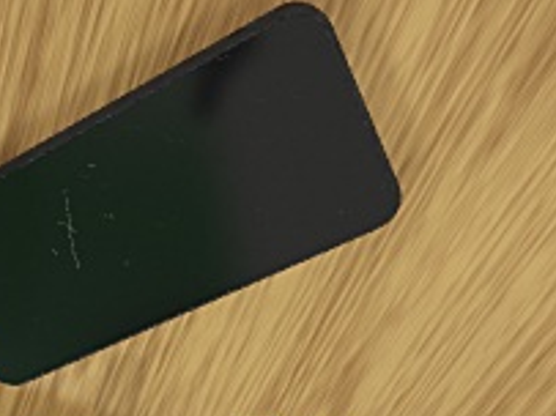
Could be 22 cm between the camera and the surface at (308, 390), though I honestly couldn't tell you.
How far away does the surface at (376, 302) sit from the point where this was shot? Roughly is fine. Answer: 24 cm.
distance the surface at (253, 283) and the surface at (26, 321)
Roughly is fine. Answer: 7 cm.
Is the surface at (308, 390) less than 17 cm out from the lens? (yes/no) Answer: No.
